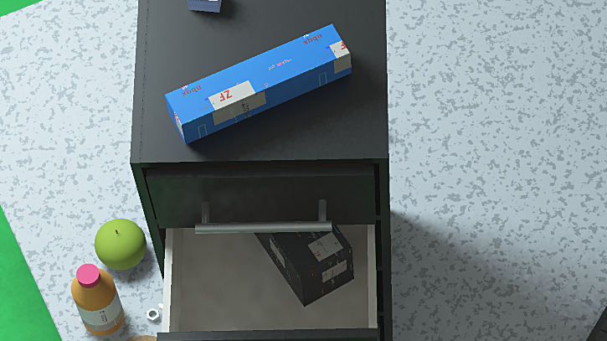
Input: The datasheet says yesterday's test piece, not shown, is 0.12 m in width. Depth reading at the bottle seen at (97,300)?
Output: 2.3 m
